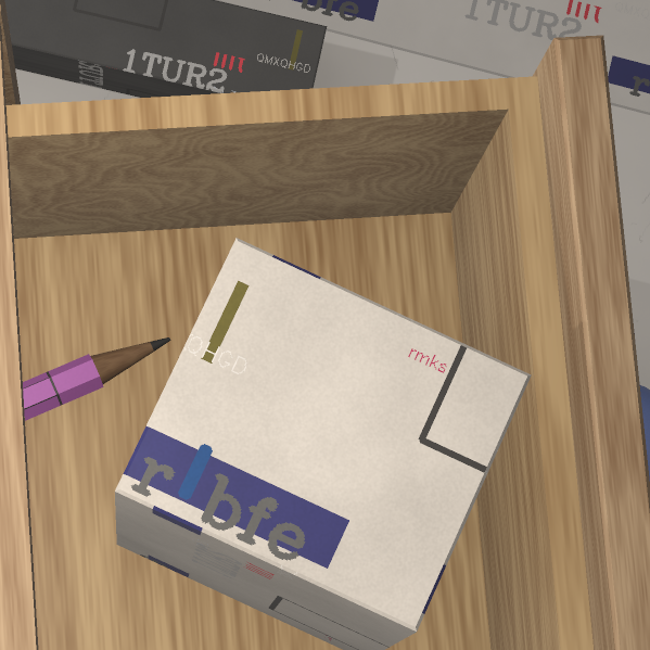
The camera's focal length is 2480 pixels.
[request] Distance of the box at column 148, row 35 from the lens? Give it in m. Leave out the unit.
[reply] 1.191
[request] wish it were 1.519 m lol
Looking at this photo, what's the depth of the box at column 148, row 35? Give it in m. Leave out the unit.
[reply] 1.191
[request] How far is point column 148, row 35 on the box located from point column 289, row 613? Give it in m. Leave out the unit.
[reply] 0.574
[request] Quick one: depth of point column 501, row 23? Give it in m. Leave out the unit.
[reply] 2.161
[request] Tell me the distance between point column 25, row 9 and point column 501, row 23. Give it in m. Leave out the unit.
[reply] 1.023
